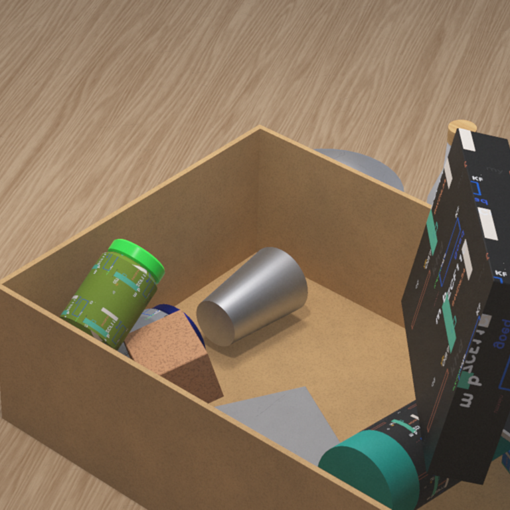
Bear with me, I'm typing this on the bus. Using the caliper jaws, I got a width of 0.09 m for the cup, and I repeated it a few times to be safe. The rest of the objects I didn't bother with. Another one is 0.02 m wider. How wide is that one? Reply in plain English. That would be 0.11 m.
